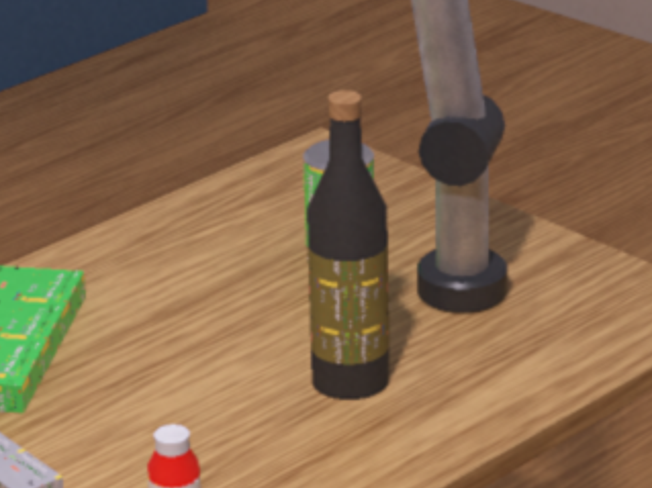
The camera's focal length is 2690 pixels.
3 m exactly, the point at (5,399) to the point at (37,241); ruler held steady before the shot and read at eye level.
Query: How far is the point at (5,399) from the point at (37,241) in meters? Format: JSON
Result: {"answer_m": 3}
